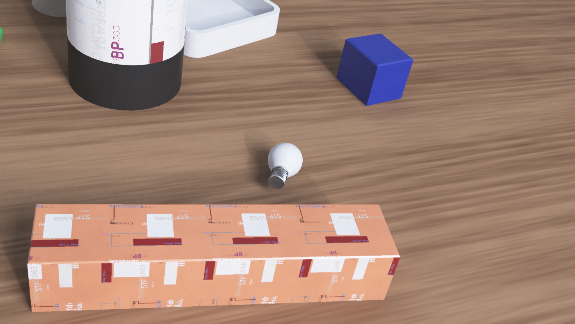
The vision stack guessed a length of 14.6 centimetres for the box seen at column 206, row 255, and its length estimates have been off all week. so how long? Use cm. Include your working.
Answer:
Distance ≈ 37.2 cm
Edges: (28, 258), (399, 258)
Apparent size = 399 - 28 = 371 px
Focal length ≈ 690 px
Physical size = distance × apparent size / focal length = 37.2 × 371 / 690 = 20.0 cm
